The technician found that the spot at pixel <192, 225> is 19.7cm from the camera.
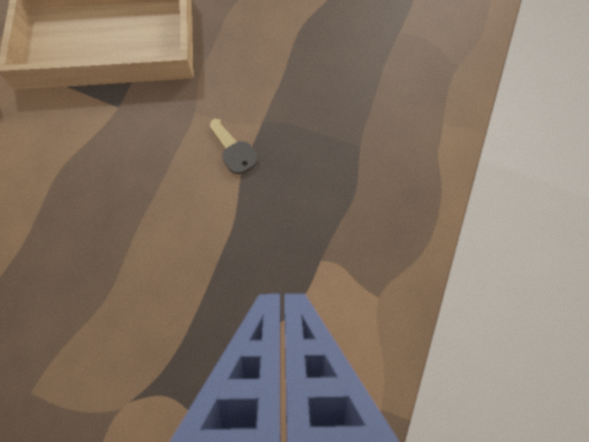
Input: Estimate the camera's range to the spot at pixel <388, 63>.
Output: approximately 23.7cm
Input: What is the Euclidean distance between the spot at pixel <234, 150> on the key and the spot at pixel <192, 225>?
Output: approximately 4.7cm
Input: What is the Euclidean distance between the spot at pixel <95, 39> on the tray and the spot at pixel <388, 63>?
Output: approximately 17.9cm
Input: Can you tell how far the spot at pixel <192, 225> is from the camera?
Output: 19.7cm
